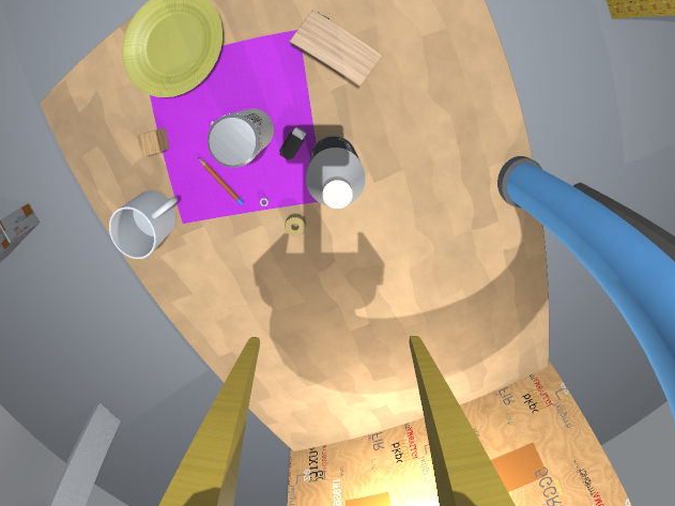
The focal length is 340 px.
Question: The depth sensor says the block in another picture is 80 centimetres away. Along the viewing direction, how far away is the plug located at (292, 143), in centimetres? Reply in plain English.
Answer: It's about 47 centimetres away.

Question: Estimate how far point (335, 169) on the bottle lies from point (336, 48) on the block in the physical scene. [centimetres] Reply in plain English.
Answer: roughly 19 centimetres

